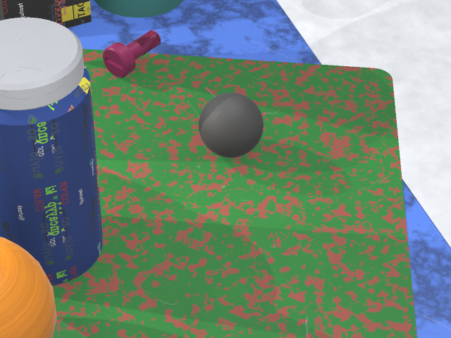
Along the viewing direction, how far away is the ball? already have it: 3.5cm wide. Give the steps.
True span ≈ 3.5 cm, as given
Edges: (199, 125), (263, 125)
Span in pixels = 263 − 199 = 64 px
Focal length ≈ 970 px
Distance from the camera = focal length × true span ÷ span in pixels = 970 × 3.5 ÷ 64 = 53.0 cm
